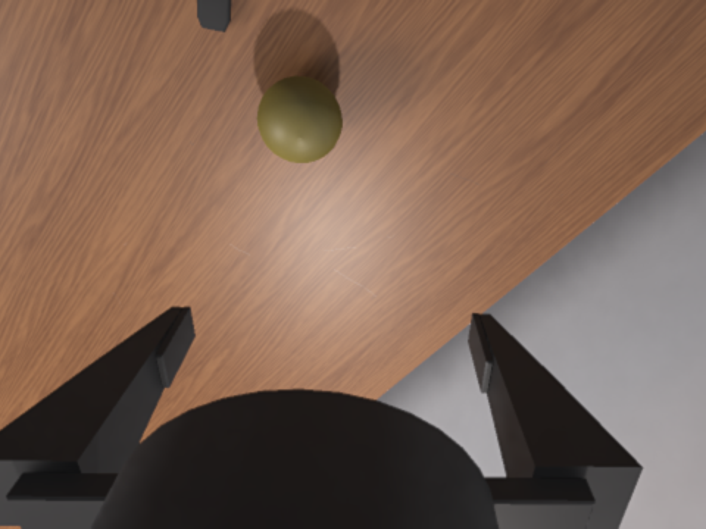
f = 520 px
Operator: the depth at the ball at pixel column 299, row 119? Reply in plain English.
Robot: I'd estimate 324mm.
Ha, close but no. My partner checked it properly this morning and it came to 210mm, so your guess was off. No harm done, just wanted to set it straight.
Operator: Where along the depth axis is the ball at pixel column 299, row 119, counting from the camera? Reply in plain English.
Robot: The answer is 210mm.
